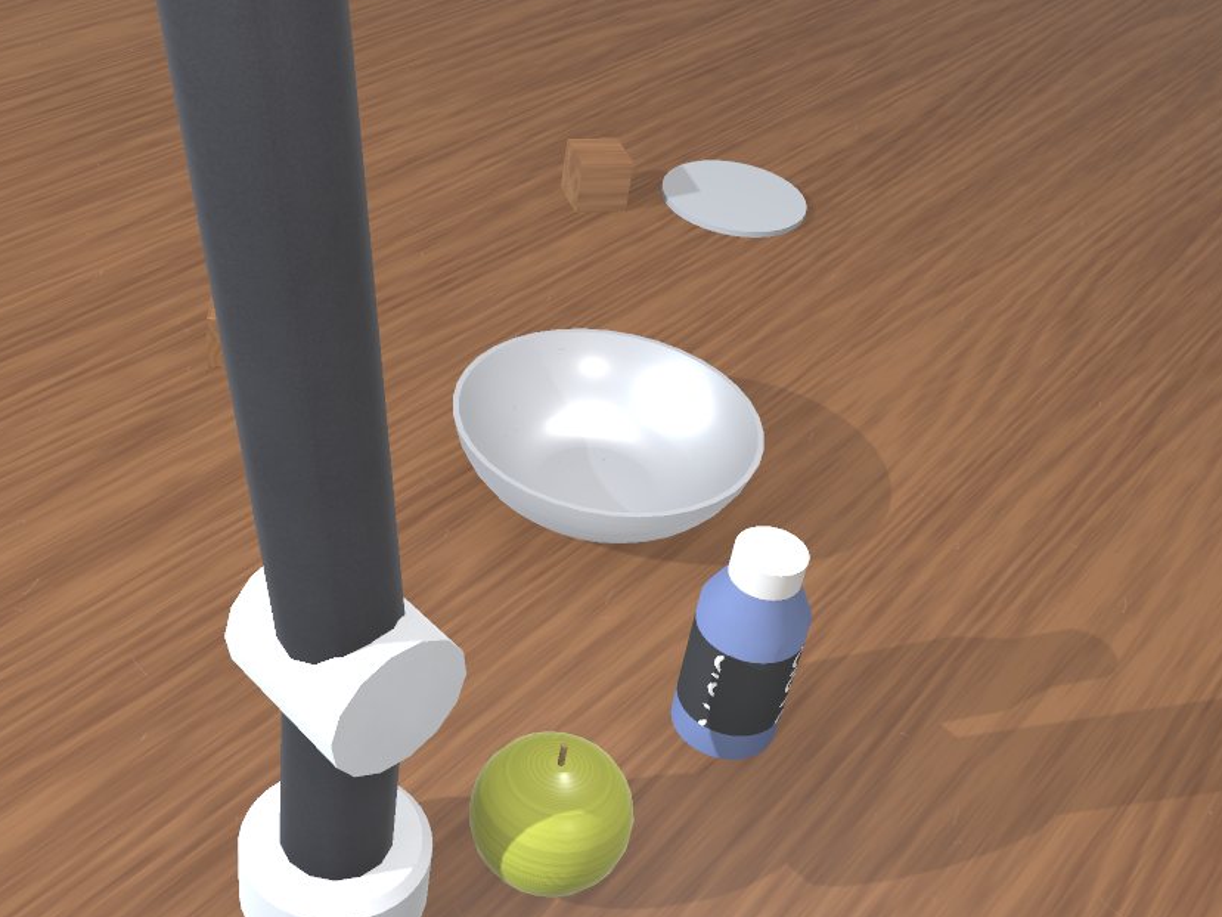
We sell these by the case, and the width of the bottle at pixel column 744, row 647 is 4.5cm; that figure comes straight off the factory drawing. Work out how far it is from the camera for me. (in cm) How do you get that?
Real size ≈ 4.5 cm (from the question)
Edge pixels: (691, 627), (799, 657)
Apparent size = √((799 − 691)² + (657 − 627)²) = 112 px
Focal length ≈ 1530 px
Depth = focal length × real size / apparent size = 1530 × 4.5 / 112 = 61.5 cm
